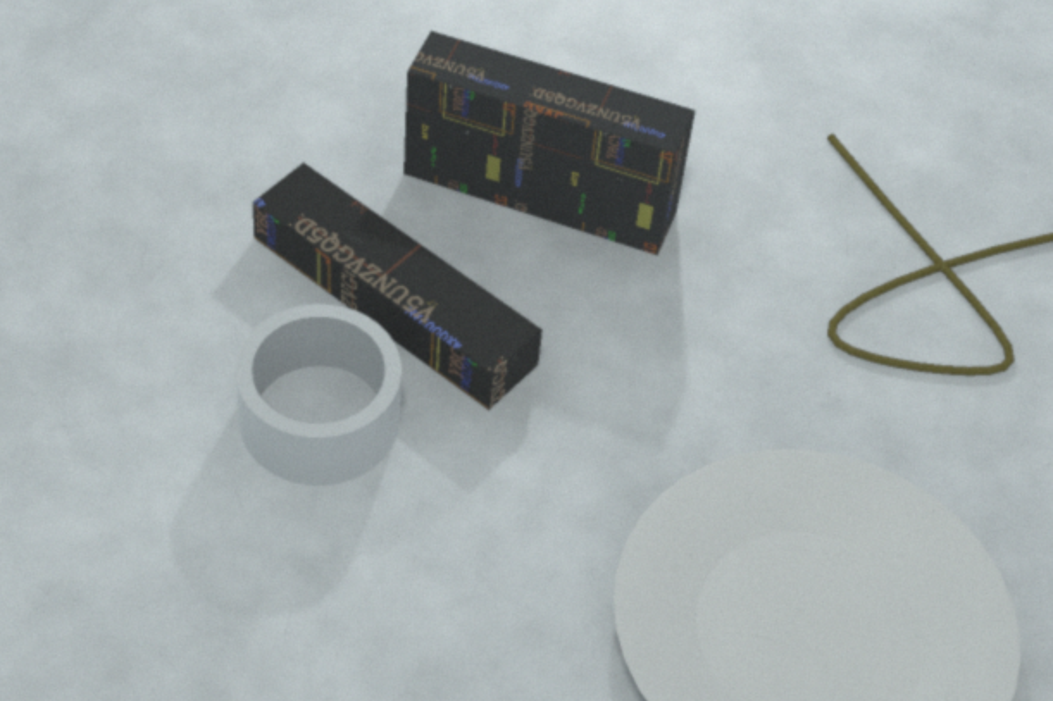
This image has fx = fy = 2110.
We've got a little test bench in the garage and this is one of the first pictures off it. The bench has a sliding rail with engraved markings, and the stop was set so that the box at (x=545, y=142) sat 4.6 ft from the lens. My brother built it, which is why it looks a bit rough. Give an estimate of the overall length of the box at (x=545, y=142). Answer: Around 0.6 ft.
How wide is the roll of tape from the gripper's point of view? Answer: Around 0.3 ft.
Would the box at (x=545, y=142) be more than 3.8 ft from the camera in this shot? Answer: Yep.
